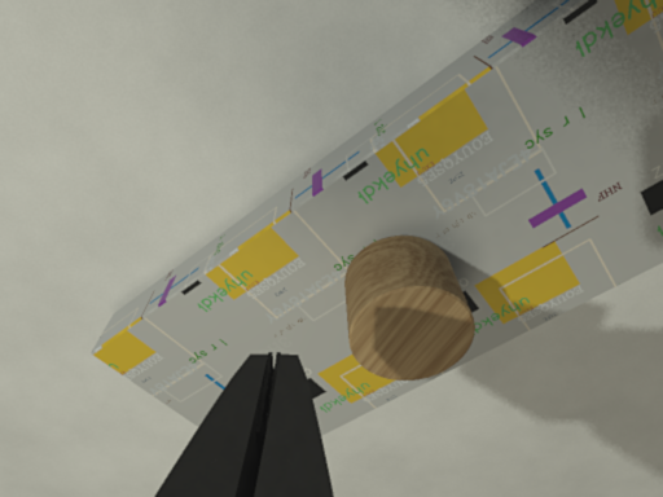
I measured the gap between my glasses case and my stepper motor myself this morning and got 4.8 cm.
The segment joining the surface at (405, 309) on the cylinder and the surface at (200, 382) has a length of 10.3 cm.
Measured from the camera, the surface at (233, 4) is 14.2 cm away.
